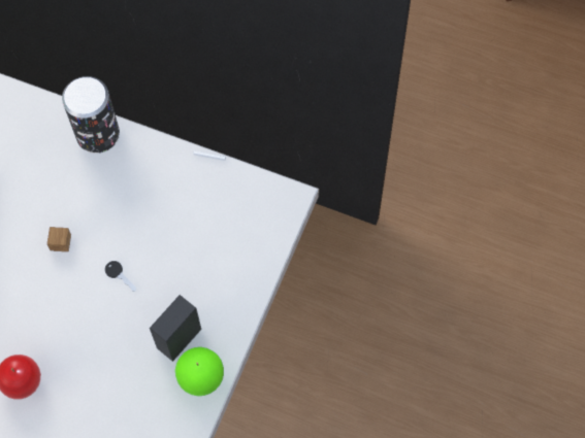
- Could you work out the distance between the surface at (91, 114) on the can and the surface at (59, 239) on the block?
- 0.18 metres
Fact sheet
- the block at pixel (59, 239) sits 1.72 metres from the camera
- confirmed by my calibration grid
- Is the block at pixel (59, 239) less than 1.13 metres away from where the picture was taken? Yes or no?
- no
